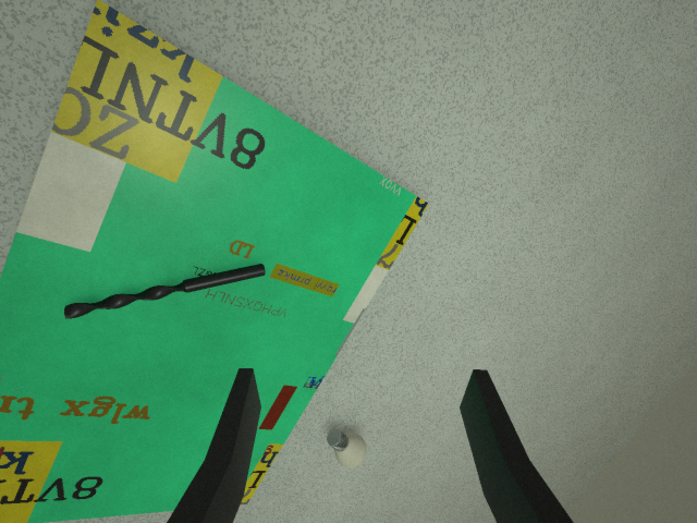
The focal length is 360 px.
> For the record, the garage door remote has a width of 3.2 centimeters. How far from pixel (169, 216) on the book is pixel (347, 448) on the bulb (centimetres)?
20.3 centimetres.
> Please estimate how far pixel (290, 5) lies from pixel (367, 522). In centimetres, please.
42.5 centimetres.
